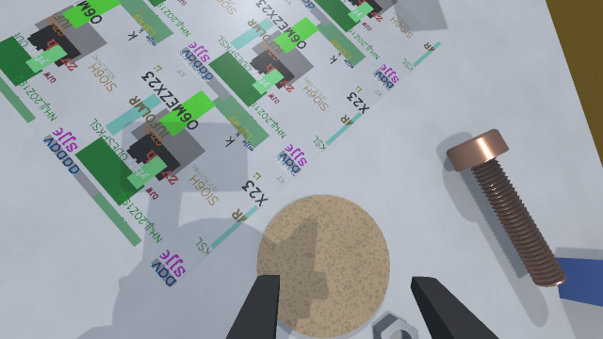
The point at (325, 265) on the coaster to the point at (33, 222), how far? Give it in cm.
18.8
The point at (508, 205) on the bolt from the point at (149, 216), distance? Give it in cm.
25.1
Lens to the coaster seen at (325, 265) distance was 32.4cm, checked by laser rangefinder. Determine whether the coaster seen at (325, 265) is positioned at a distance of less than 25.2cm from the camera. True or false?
False.
